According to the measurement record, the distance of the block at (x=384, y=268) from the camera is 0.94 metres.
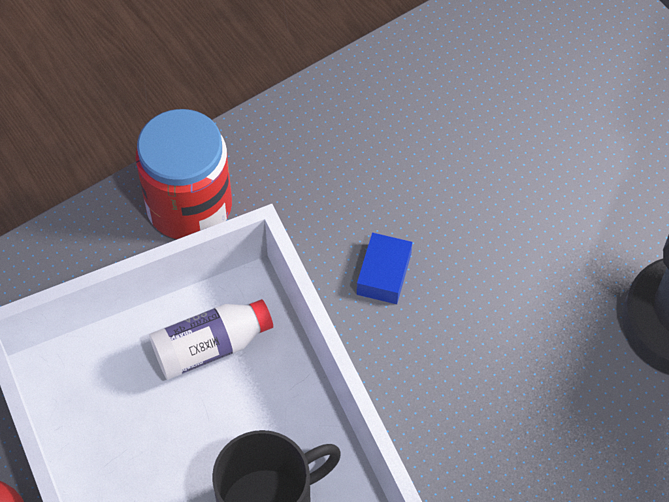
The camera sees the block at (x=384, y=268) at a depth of 0.94 metres.
